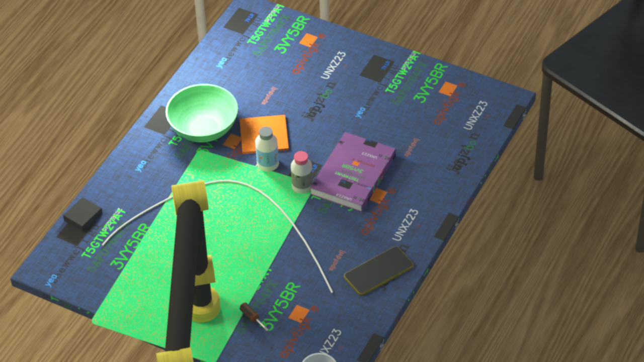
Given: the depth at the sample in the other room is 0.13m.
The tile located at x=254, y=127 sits 4.23m from the camera.
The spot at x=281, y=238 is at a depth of 4.01m.
